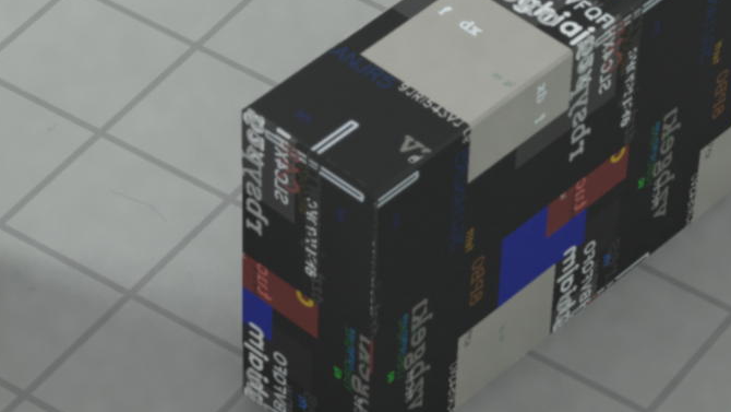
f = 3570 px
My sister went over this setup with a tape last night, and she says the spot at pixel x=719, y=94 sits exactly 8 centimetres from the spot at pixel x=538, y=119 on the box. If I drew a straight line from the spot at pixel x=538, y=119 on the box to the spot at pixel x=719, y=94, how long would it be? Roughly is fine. 8 centimetres
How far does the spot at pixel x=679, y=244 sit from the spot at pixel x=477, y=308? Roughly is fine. 8 centimetres
